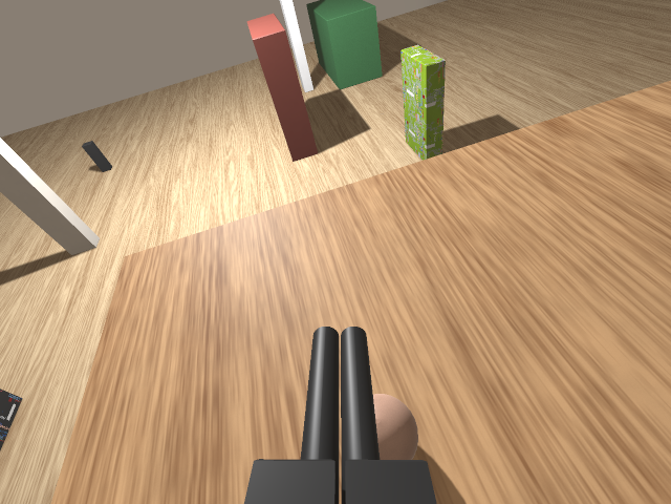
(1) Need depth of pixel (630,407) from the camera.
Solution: 26.8 cm.
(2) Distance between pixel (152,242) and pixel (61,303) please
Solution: 50.7 cm.
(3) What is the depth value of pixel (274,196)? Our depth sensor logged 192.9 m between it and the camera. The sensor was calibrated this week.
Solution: It looks closer to 192.9 cm, so I'd double-check that 192.9 m.
